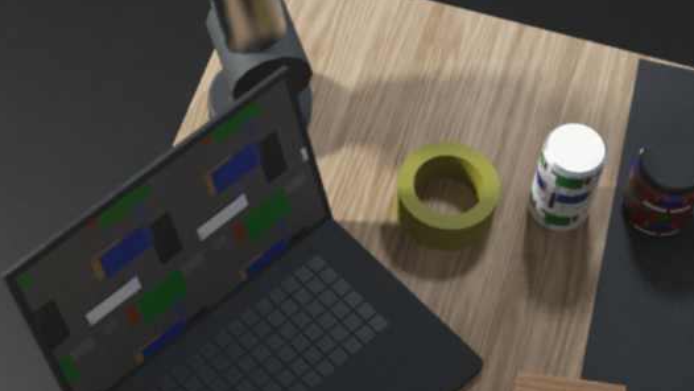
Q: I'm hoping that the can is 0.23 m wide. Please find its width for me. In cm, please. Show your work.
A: Depth ≈ 158.7 cm
Endpoints: (537, 167), (595, 186)
Apparent span = sqrt((595 - 537)^2 + (186 - 167)^2) = 61 px
Focal length ≈ 1520 px
True span = depth * apparent span / focal length = 158.7 * 61 / 1520 = 6.4 cm
